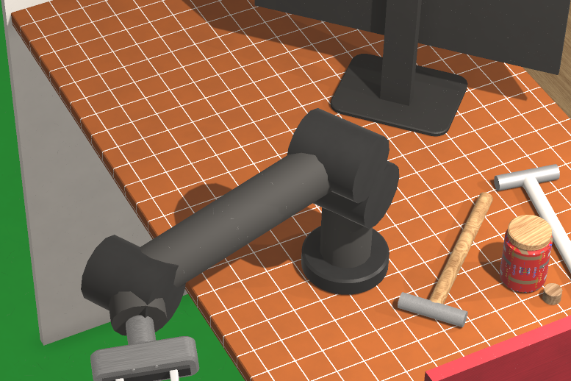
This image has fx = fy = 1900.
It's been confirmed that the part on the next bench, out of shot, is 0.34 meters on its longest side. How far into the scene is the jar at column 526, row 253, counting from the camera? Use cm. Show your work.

Actual size: about 12.8 cm
Edges: (520, 291), (532, 214)
Size in pixels = sqrt((532 - 520)^2 + (291 - 214)^2) = 78 px
Depth = focal length * actual size / size in pixels = 1900 * 12.8 / 78 = 311.8 cm
